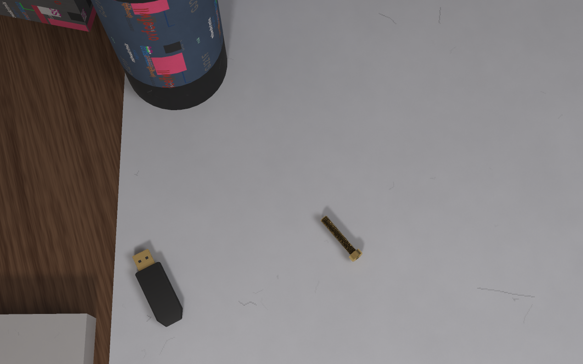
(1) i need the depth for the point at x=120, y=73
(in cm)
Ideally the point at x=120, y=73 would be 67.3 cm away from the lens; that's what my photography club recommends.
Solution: Roughly 56.3 cm.
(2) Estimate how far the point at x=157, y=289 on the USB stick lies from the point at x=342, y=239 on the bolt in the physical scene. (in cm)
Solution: Approximately 13 cm.
